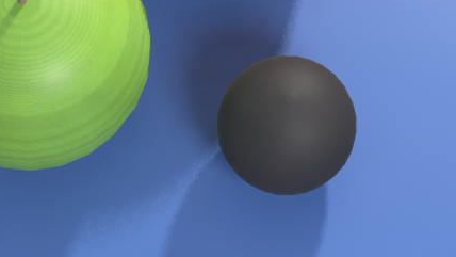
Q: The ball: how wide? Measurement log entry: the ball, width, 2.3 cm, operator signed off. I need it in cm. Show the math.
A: True size = 2.3 cm (from the question)
There's nothing to calculate: the width is 2.3 cm.
